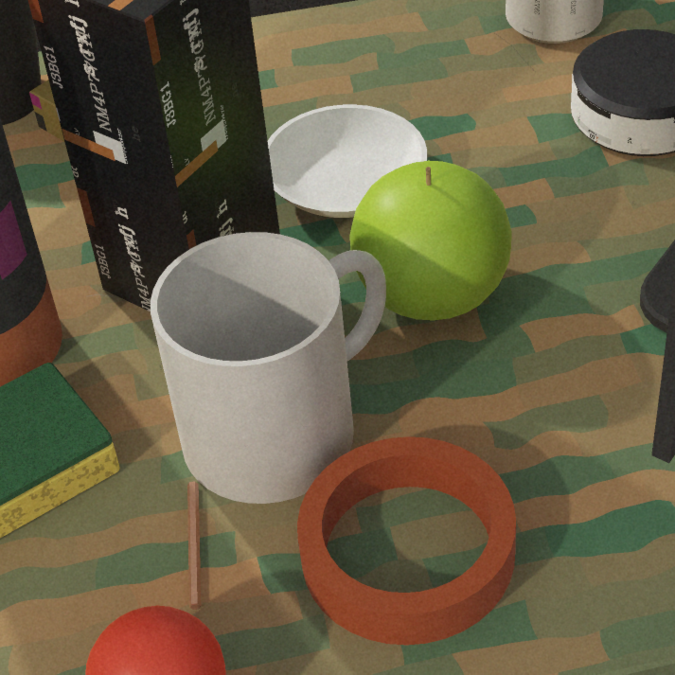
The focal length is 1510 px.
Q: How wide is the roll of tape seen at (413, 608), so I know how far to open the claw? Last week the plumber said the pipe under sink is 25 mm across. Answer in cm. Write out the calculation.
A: Distance from the camera ≈ 66.8 cm
Edge pixels: (298, 540), (515, 540)
Apparent span = 515 − 298 = 217 px
Physical span = distance from the camera × apparent span ÷ focal length = 66.8 × 217 ÷ 1510 = 9.6 cm
